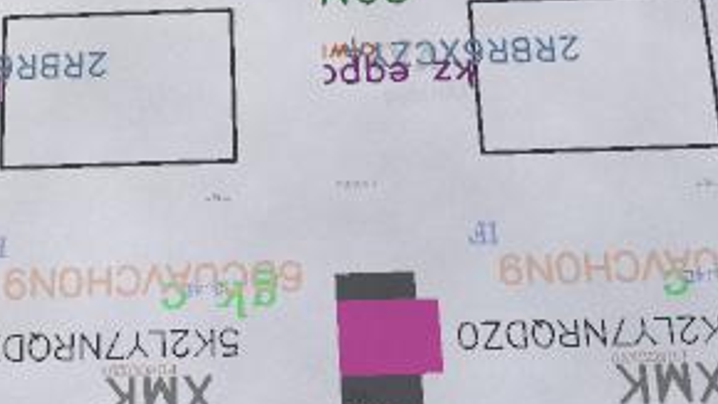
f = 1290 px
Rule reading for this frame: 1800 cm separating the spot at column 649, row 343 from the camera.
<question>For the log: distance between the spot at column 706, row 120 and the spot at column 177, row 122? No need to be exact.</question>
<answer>10 cm</answer>
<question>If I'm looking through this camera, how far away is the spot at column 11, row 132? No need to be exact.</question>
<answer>25 cm</answer>
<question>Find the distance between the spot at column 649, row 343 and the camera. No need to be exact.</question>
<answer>1800 cm can't be right. It looks like about 24 cm.</answer>
